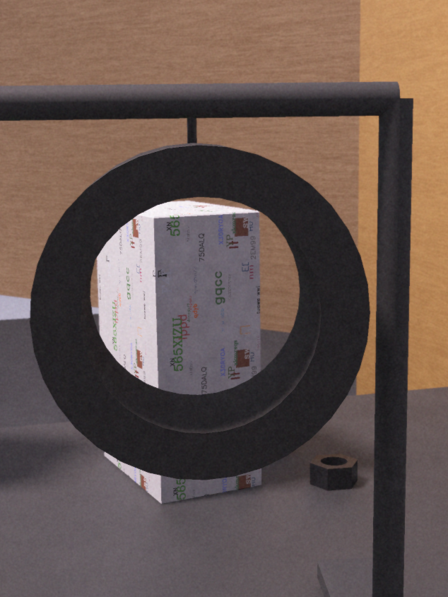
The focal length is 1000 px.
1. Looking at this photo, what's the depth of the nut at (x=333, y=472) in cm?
58.9 cm
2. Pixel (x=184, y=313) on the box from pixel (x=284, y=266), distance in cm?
402.9 cm
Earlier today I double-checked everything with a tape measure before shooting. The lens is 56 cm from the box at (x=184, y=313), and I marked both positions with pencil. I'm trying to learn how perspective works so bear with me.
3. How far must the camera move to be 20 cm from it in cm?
36 cm
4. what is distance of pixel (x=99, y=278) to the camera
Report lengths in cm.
63.5 cm
